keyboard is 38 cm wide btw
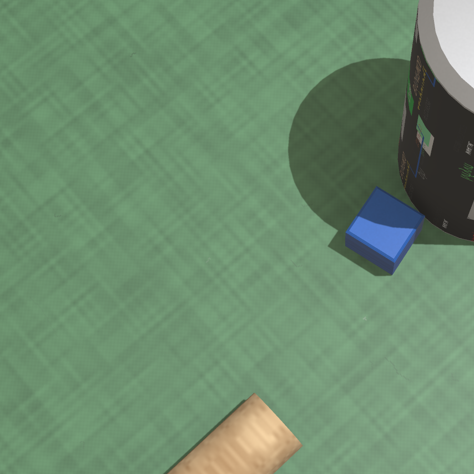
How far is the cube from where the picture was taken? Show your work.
Real size ≈ 2.2 cm
Edge pixels: (357, 213), (410, 246)
Size in pixels = sqrt((410 - 357)^2 + (246 - 213)^2) = 62 px
Focal length ≈ 1090 px
Distance = focal length * real size / size in pixels = 1090 * 2.2 / 62 = 38.7 cm
